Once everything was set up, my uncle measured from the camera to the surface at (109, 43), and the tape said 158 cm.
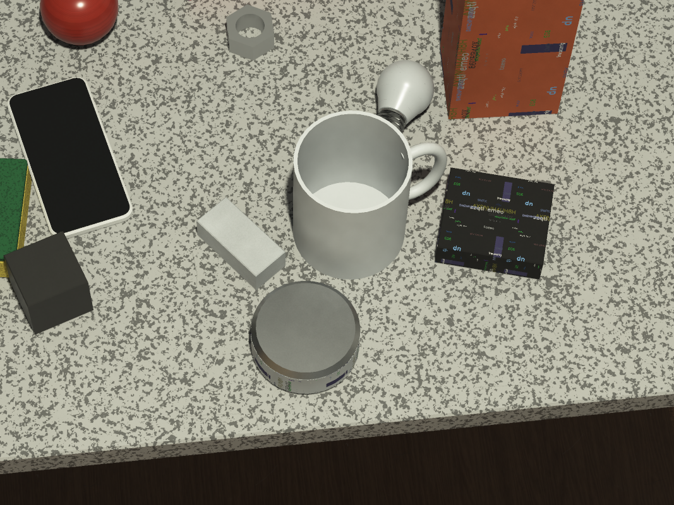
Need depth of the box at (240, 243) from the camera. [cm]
about 147 cm
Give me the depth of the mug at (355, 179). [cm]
about 152 cm
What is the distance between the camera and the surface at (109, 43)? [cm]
158 cm
